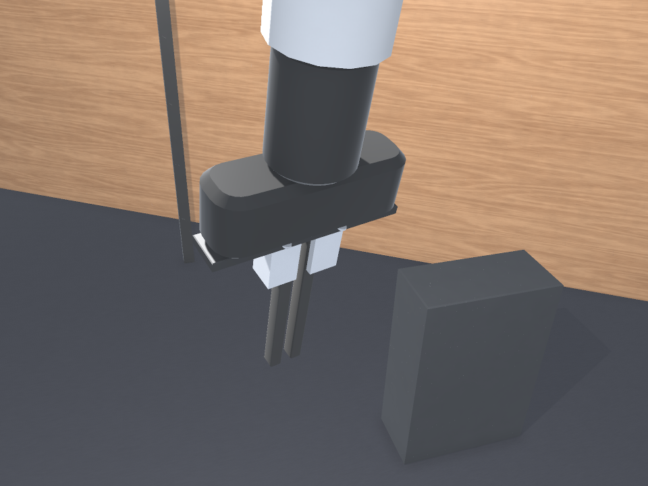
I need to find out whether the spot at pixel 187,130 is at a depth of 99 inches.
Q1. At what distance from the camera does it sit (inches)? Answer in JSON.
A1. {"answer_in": 115.5}

